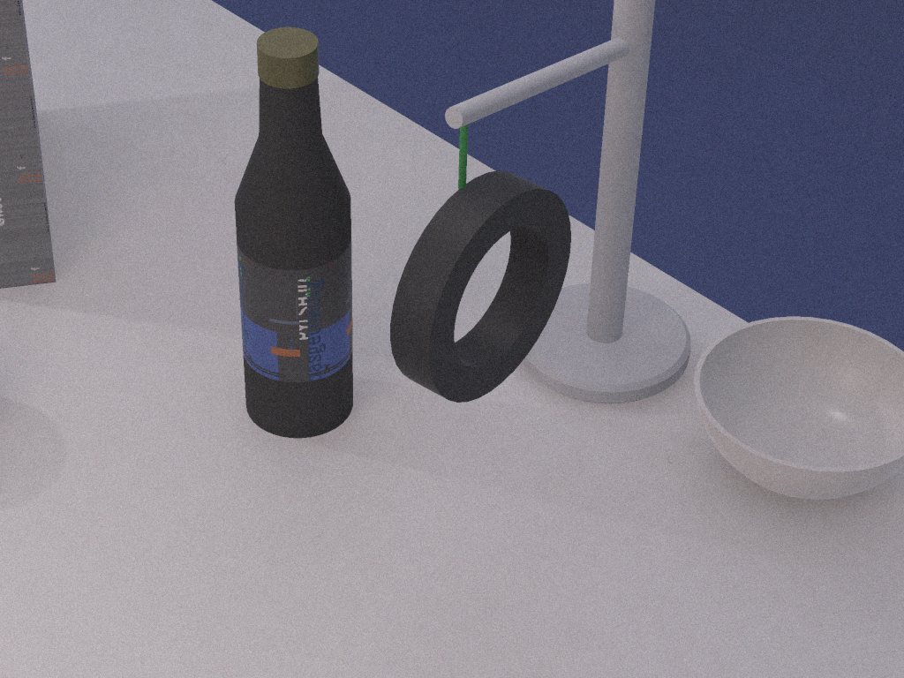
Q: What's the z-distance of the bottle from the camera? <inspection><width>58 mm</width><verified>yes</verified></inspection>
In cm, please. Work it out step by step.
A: Actual size ~ 5.8 cm (as stated)
Edge pixels: (237, 233), (351, 231)
Size in pixels = sqrt((351 - 237)**2 + (233 - 231)**2) = 114 px
Focal length ~ 1950 px
Depth = focal length * actual size / size in pixels = 1950 * 5.8 / 114 = 99.2 cm
